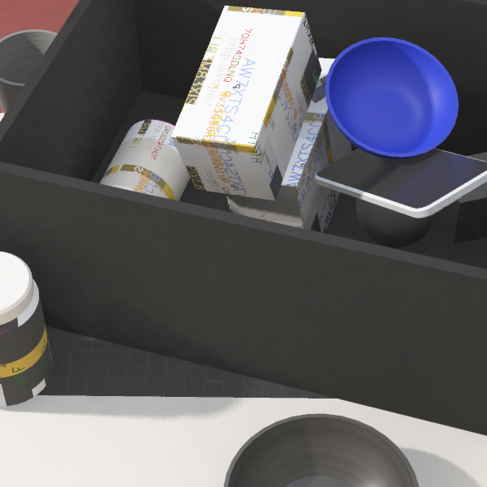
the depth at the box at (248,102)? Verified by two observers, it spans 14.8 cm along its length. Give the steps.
Actual span = 14.8 cm (given)
Opposite edges: (215, 192), (279, 11)
Span in pixels = sqrt((279 - 215)^2 + (192 - 11)^2) = 192 px
Focal length ≈ 1300 px
Distance = focal length * actual span / span in pixels = 1300 * 14.8 / 192 = 100.2 cm
